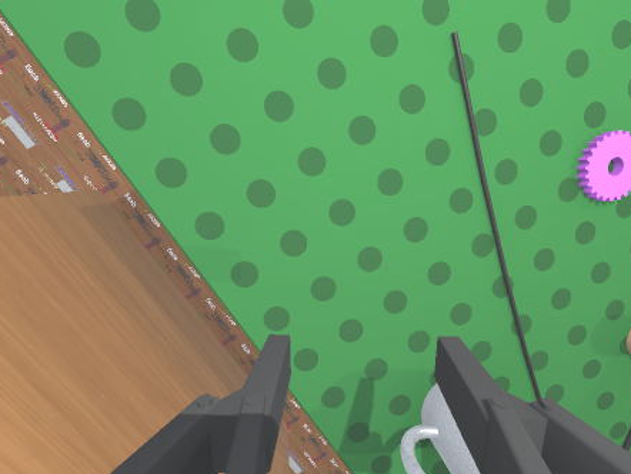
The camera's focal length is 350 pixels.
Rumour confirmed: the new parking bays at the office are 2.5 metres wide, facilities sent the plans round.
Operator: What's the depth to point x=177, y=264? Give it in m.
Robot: ~0.869 metres
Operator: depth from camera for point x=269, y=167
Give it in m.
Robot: ~0.241 metres
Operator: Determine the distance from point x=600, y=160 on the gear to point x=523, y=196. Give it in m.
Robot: ~0.063 metres
